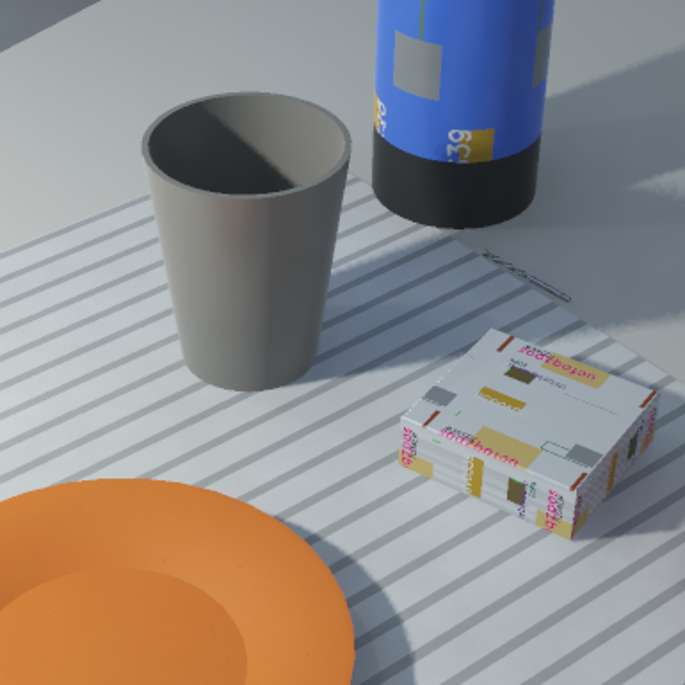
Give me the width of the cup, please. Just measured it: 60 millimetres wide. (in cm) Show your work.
True span = 6.0 cm (your figure)
There's nothing to calculate: the width is 6.0 cm.
